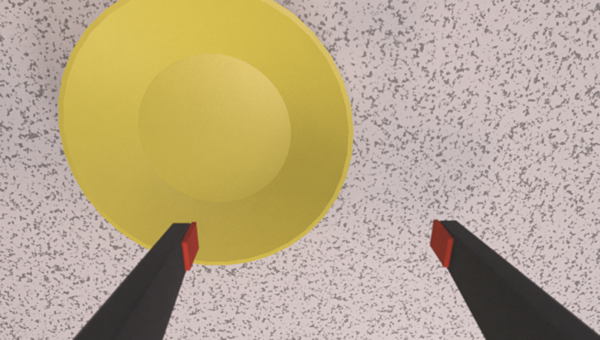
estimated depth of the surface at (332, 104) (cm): 22.5
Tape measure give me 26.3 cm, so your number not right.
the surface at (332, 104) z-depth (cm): 26.3
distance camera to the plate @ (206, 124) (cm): 28.5
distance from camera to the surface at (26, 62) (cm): 27.2
